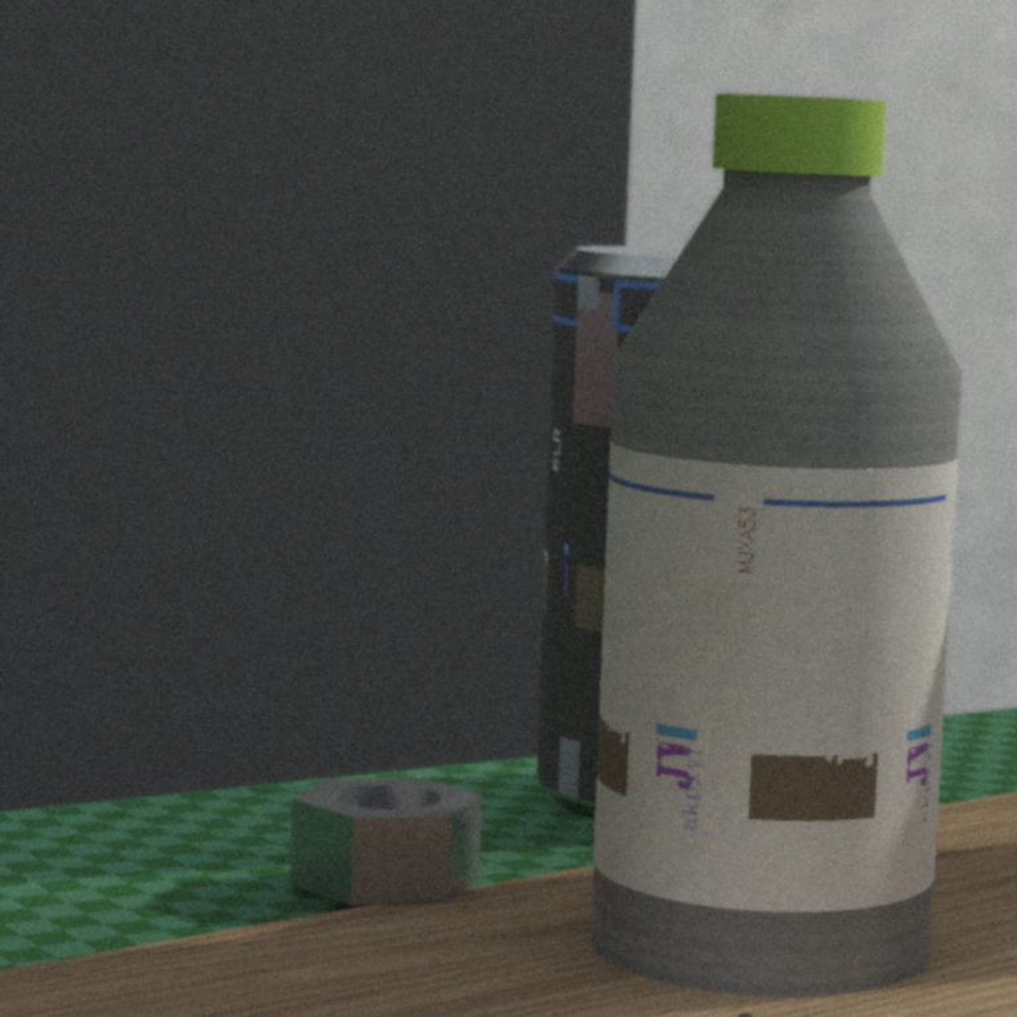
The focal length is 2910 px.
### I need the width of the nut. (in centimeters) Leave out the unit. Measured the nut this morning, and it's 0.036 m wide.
3.6

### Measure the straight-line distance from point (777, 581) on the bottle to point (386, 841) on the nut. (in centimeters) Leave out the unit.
10.3

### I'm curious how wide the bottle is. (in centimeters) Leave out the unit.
6

